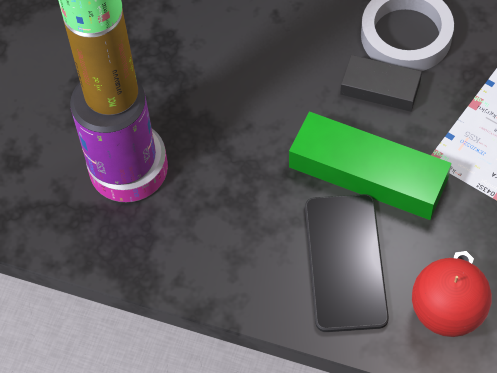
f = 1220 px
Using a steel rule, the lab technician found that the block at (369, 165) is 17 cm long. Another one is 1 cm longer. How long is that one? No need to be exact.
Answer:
18 cm
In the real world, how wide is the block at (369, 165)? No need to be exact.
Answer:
7 cm
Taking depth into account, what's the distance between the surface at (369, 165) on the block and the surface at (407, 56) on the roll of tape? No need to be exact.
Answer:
16 cm
